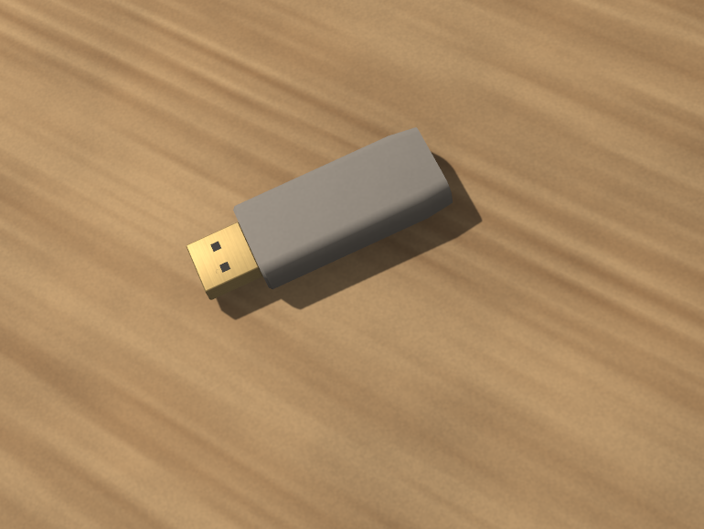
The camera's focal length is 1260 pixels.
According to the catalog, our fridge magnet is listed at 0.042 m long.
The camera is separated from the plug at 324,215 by 0.255 m.
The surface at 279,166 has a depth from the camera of 0.273 m.
